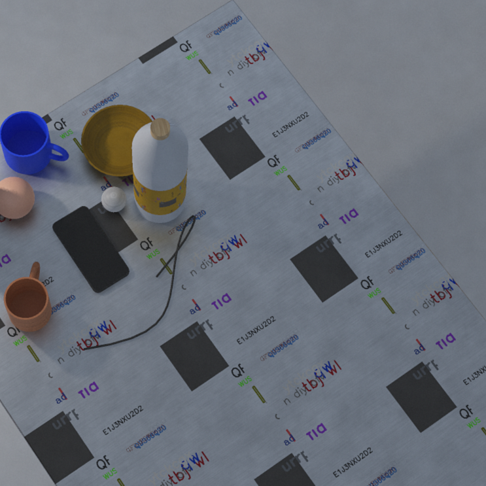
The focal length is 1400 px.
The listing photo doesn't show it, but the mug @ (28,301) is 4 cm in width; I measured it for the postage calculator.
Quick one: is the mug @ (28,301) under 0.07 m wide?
yes
